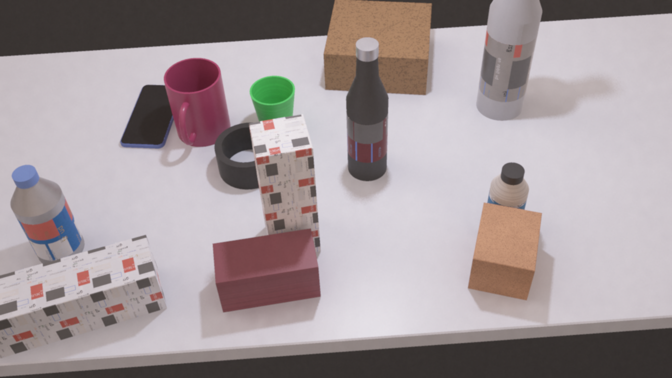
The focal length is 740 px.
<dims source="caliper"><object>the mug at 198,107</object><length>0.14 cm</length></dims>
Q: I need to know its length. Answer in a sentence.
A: About 0.14 meters, going by the photo. Is 0.14 cm a typo?
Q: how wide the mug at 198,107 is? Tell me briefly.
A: Close to 0.085 meters.
